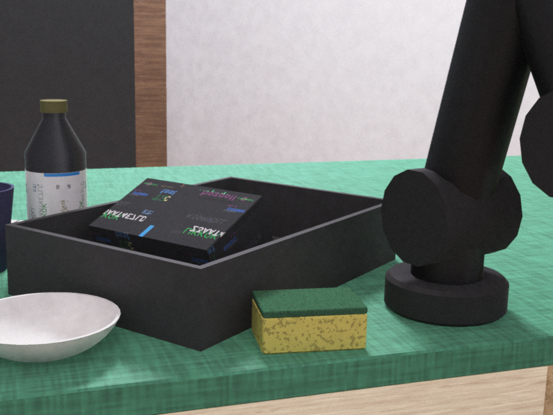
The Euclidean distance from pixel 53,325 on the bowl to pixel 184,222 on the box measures 17.2 cm.
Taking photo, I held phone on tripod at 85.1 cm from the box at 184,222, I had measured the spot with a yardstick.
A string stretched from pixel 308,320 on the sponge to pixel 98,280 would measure 20.8 cm.
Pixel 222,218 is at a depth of 84.1 cm.
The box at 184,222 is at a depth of 85.1 cm.
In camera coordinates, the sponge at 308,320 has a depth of 71.4 cm.
